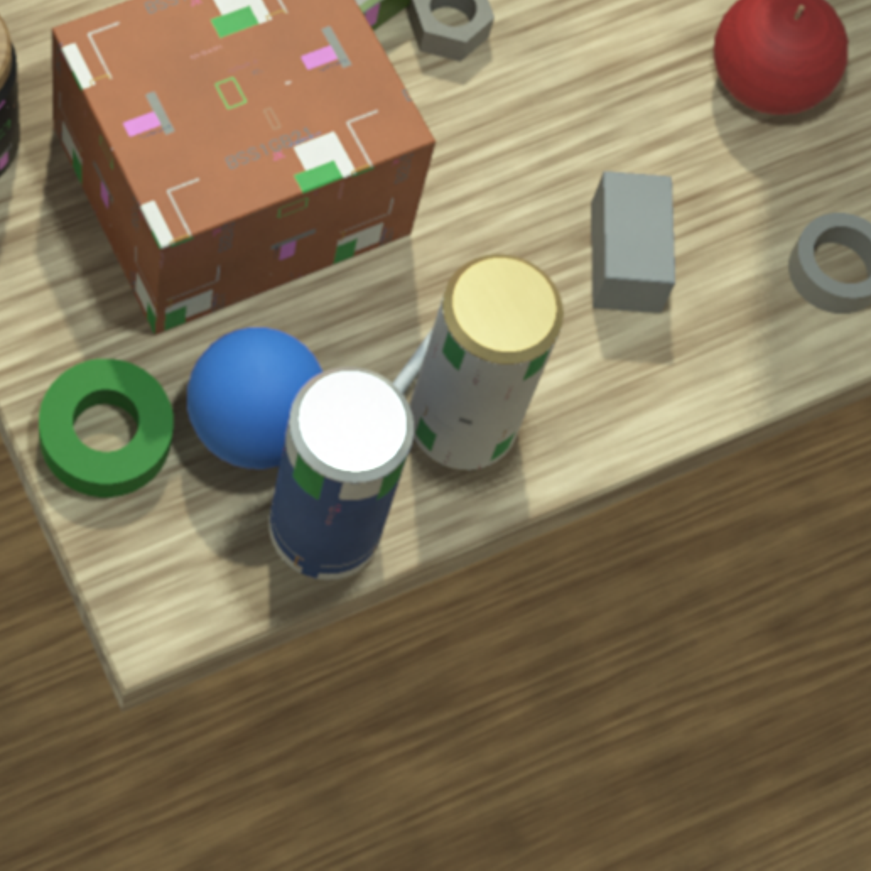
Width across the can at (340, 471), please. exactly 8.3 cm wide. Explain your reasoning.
Physical size ≈ 8.3 cm (as stated)
Answer: 8.3 cm
